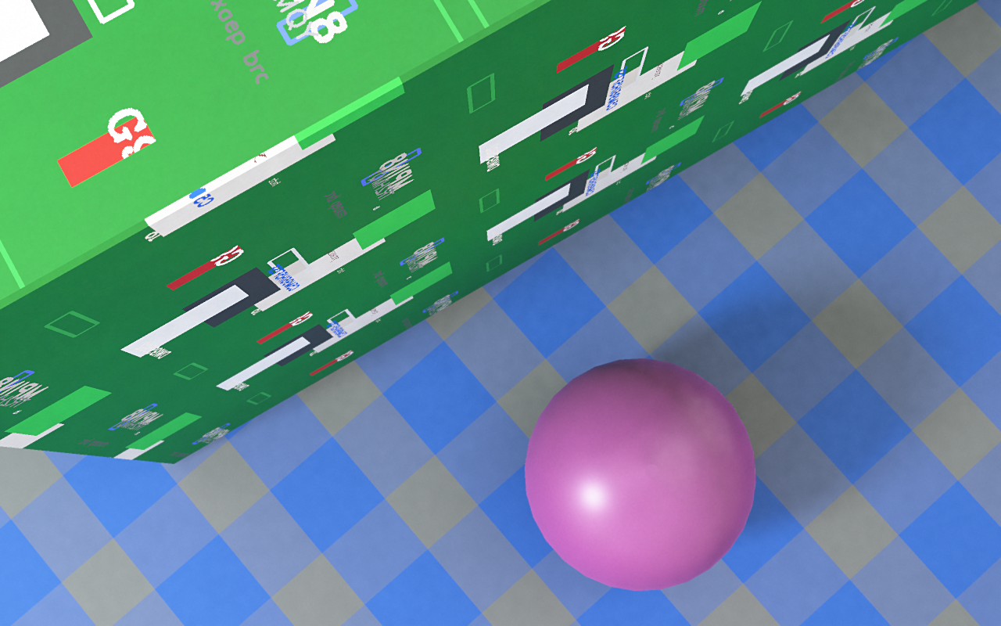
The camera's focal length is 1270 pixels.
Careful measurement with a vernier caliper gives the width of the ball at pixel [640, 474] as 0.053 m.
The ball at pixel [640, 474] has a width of 0.053 m.
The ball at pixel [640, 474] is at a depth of 0.278 m.
